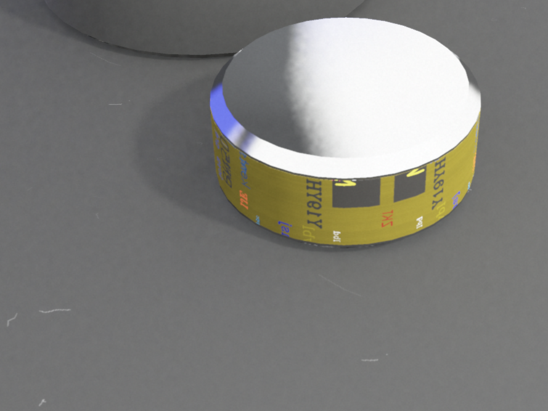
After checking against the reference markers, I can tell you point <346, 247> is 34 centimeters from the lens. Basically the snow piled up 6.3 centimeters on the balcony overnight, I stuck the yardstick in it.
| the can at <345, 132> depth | 33.1 centimeters |
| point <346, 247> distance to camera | 34 centimeters |
